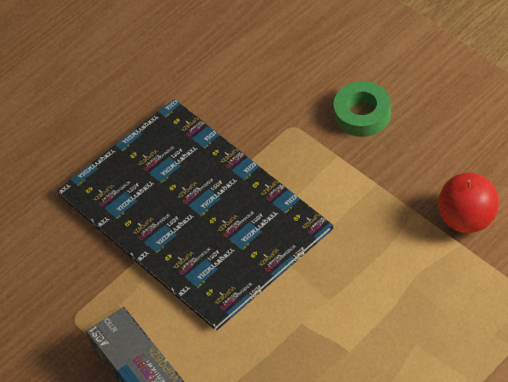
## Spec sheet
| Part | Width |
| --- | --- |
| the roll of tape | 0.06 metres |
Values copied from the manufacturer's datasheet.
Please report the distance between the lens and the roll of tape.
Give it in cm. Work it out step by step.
Real size = 6.0 cm (given)
Edges: (334, 109), (390, 109)
Size in pixels = 390 - 334 = 56 px
Focal length ≈ 1560 px
Distance = focal length · real size / size in pixels = 1560 · 6.0 / 56 = 167.1 cm
